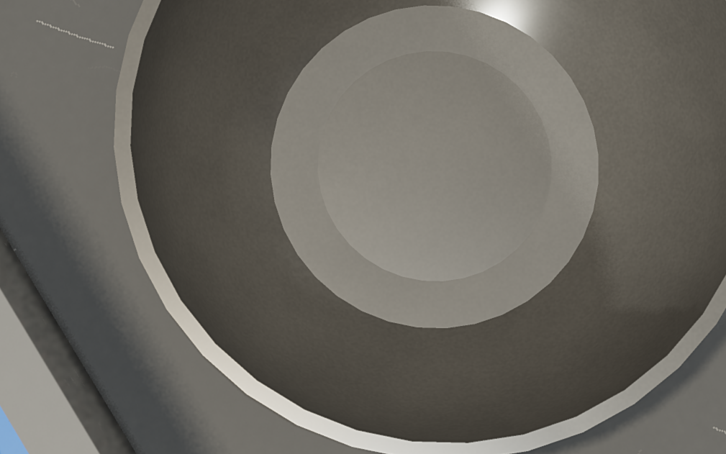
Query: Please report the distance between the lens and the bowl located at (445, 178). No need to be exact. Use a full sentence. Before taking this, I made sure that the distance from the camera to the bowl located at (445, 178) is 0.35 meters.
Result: The camera depth at the bowl located at (445, 178) is 0.35 meters.
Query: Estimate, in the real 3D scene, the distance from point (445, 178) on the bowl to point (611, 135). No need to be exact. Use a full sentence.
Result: Measured point to point, point (445, 178) on the bowl and point (611, 135) are 0.03 meters apart.
